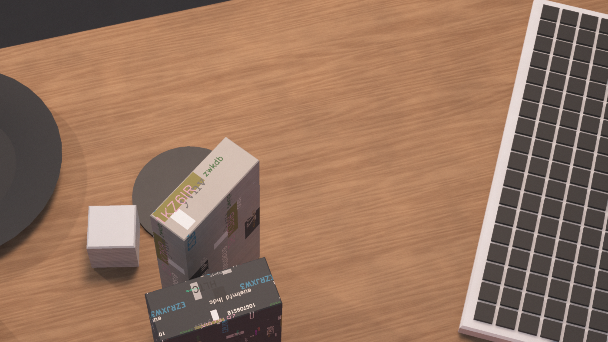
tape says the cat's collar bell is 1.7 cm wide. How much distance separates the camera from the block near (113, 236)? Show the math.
Physical span ≈ 4.3 cm
Edges: (87, 236), (139, 236)
Apparent span = 139 - 87 = 52 px
Focal length ≈ 1270 px
Depth = focal length · physical span / apparent span = 1270 · 4.3 / 52 = 105.0 cm
